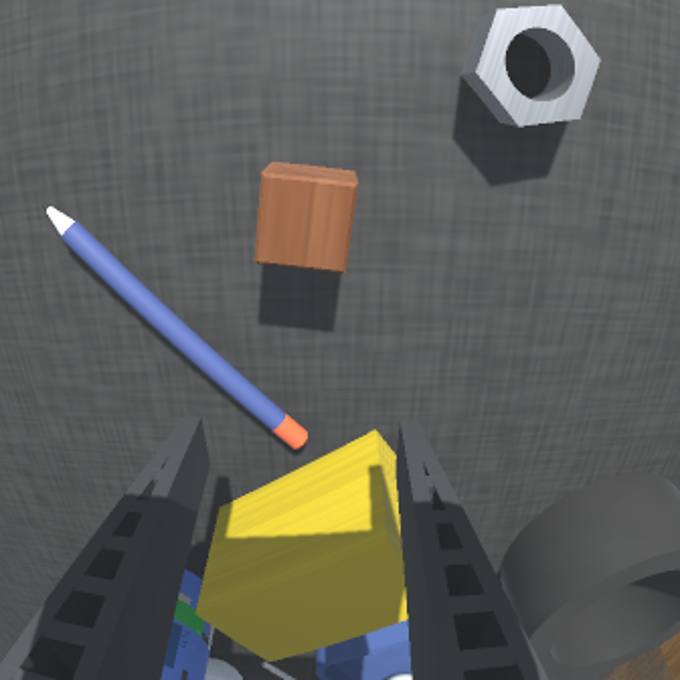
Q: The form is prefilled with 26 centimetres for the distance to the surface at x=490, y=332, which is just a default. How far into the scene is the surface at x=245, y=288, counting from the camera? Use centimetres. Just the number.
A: 16
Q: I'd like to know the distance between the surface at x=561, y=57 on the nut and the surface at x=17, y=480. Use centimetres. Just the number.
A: 27
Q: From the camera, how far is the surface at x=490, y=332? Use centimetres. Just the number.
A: 16.7
